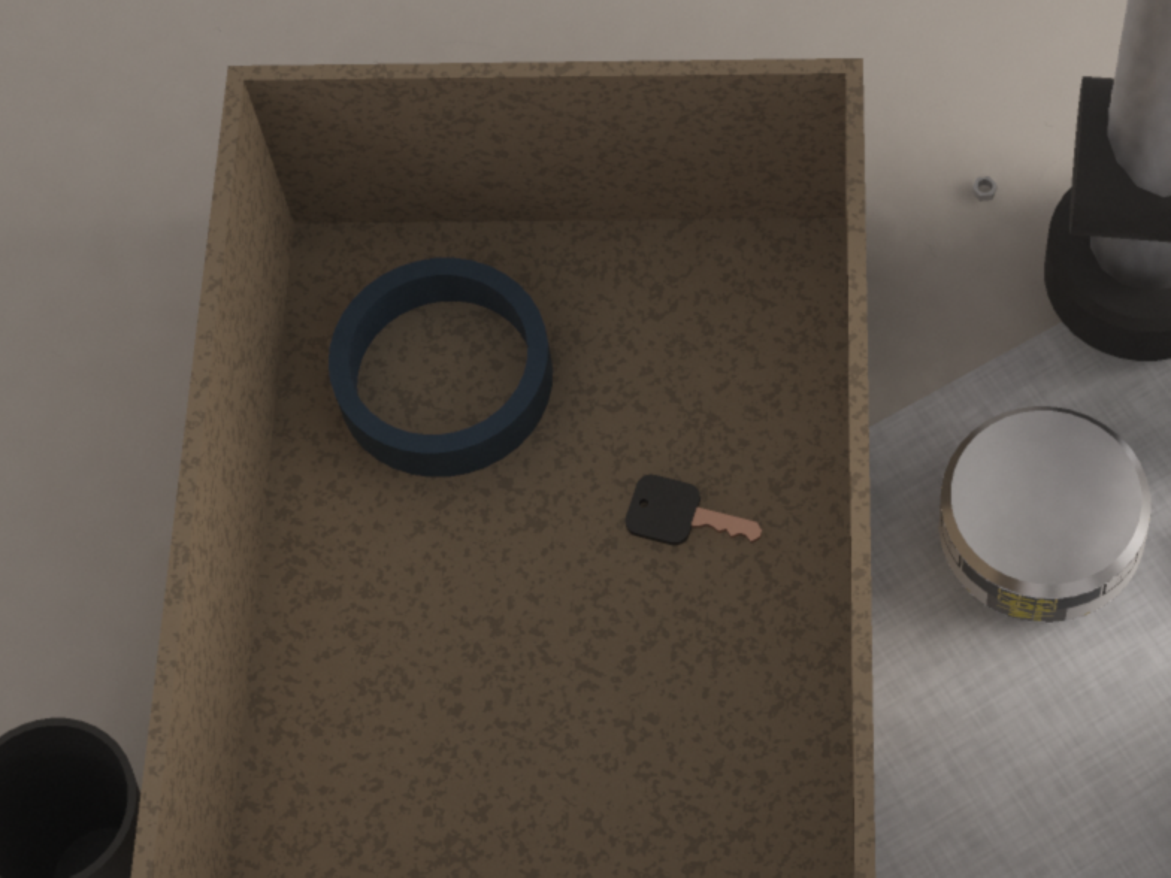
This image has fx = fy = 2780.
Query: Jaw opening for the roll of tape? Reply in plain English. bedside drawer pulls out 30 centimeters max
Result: 9.1 centimeters wide.
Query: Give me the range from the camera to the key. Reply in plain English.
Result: It's roughly 115.9 centimeters from the lens.
